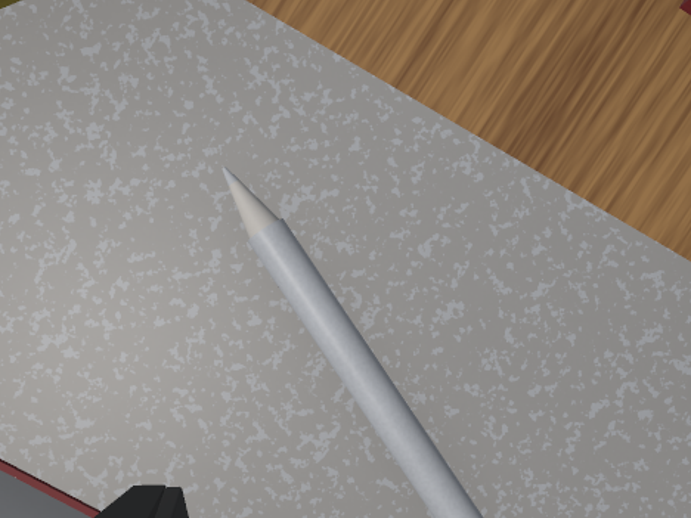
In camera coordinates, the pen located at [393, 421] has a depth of 12.1 cm.
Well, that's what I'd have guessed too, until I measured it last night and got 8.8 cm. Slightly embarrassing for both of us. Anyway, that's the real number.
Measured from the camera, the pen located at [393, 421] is 8.8 cm away.
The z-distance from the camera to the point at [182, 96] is 9.5 cm.
